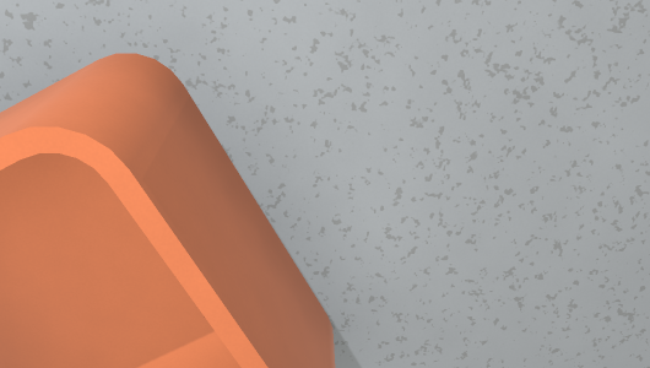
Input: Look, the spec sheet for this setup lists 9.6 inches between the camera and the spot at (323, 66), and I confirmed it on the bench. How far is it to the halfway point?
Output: 4.8 inches
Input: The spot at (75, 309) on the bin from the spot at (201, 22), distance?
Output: 5 inches
